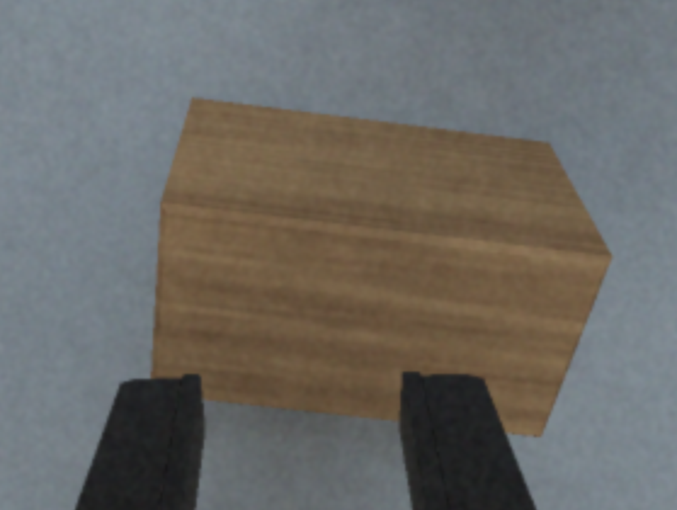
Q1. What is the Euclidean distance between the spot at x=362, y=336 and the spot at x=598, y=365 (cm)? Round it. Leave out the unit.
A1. 8

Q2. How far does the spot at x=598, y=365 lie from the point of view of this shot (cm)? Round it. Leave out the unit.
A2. 19

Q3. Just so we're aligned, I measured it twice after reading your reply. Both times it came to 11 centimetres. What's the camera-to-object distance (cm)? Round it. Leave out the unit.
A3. 11

